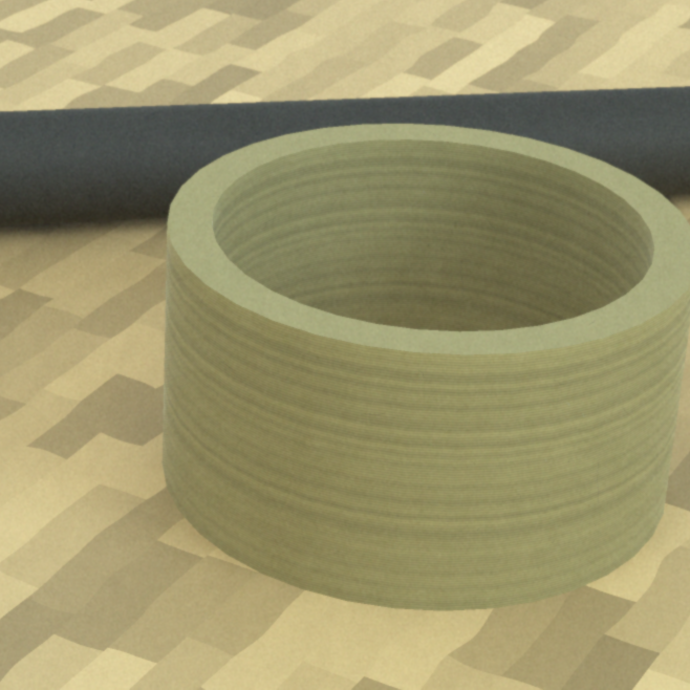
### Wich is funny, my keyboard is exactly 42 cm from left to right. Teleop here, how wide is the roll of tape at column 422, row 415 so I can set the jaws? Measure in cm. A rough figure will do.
9

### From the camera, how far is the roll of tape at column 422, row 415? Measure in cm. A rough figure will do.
36

